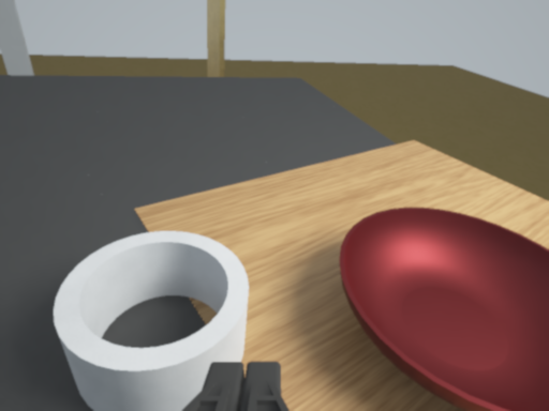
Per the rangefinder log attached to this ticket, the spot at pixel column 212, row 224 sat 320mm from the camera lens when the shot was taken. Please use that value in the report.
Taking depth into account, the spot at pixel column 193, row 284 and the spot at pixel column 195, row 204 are 118mm apart.
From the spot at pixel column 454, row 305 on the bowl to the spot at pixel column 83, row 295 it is 241mm.
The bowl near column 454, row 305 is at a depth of 259mm.
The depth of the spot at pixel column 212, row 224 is 320mm.
